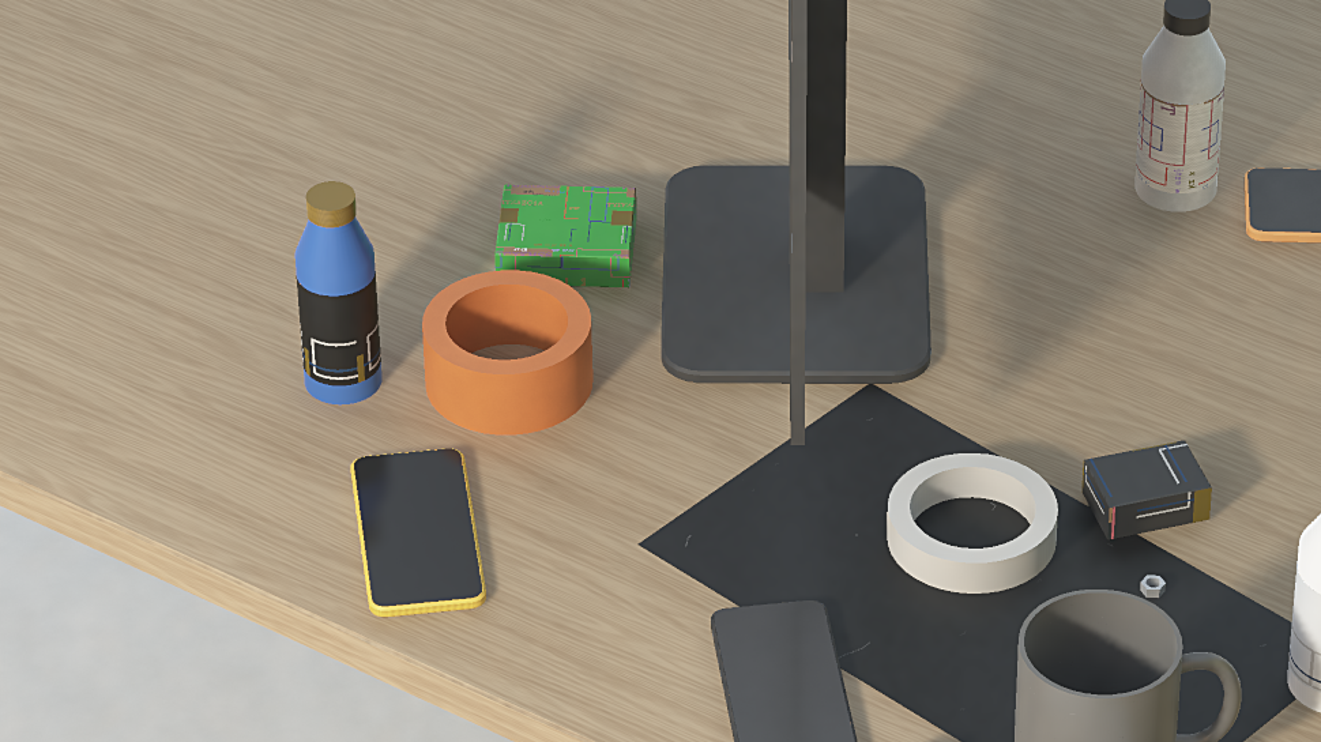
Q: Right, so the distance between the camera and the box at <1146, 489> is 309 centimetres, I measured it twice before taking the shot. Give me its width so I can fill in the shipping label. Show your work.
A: Distance from the camera: about 309.0 cm, as given
Endpoints: (1088, 501), (1205, 477)
Apparent size = sqrt((1205 - 1088)^2 + (501 - 477)^2) = 119 px
Focal length: about 5110 px
Real size = distance from the camera * apparent size / focal length = 309.0 * 119 / 5110 = 7.2 cm
